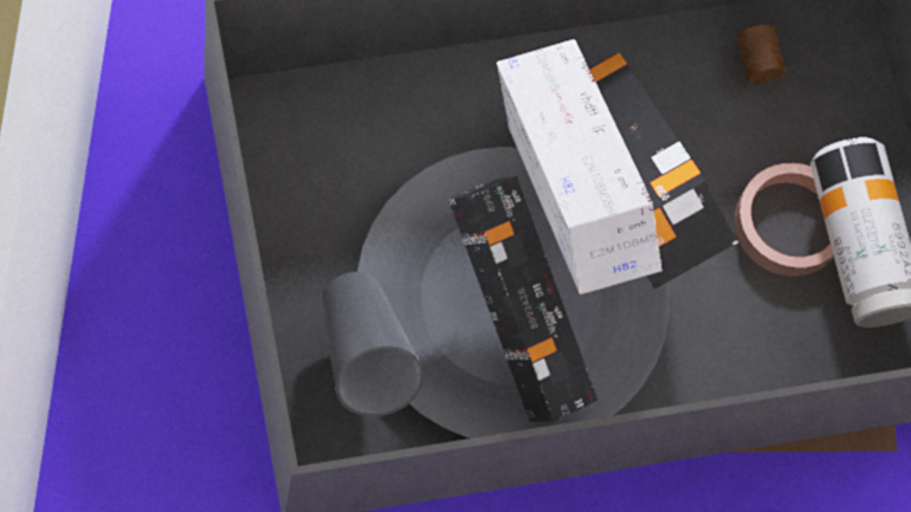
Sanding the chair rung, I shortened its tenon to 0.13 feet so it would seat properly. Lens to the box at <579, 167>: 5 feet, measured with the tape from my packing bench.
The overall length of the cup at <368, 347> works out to 0.3 feet.
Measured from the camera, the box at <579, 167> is 5 feet away.
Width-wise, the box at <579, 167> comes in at 0.2 feet.
